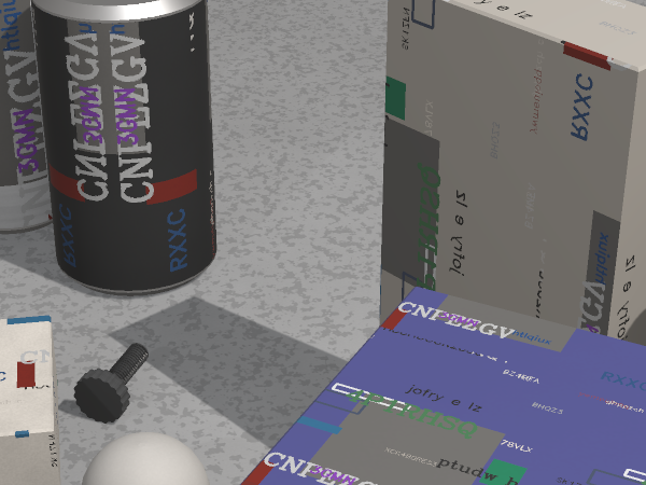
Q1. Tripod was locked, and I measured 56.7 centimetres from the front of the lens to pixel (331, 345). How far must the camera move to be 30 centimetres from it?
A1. 26.7 centimetres

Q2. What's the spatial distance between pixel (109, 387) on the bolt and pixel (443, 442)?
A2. ~28.8 centimetres

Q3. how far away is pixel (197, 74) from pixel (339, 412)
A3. ~33.3 centimetres

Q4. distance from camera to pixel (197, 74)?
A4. ~56.6 centimetres

